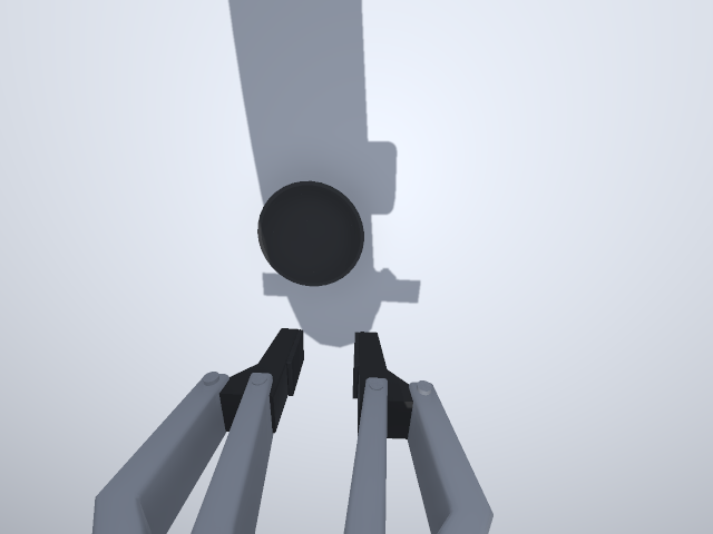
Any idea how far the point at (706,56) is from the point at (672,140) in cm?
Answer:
Around 5.4cm
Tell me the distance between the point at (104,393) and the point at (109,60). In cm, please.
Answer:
Around 33.3cm
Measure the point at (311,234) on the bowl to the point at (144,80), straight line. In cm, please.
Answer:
Around 16.8cm
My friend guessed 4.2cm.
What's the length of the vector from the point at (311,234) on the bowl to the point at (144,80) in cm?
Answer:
Around 16.8cm
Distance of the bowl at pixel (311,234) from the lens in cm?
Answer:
Around 23cm
